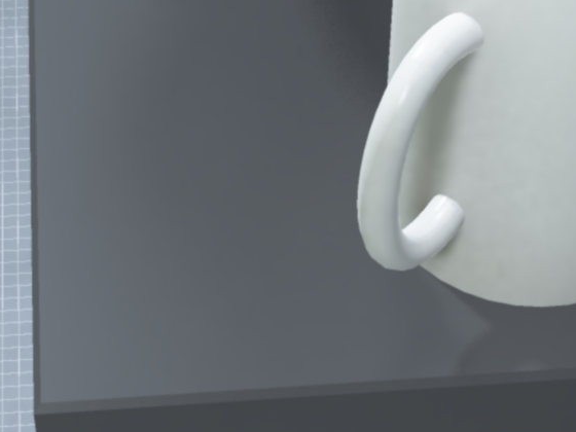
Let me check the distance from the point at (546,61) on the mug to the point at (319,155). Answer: about 4.5 inches
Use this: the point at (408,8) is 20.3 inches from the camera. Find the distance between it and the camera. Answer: 20.3 inches
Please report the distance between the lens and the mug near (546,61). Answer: about 19.5 inches
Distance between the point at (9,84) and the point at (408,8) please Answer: about 43.8 inches
